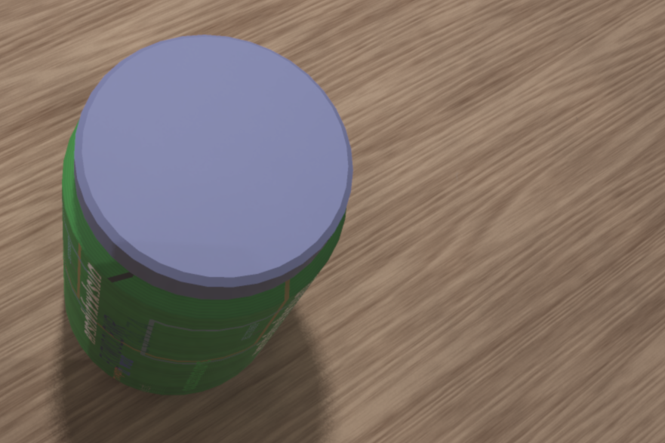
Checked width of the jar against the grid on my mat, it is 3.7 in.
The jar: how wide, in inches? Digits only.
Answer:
3.7
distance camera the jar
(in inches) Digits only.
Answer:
11.2
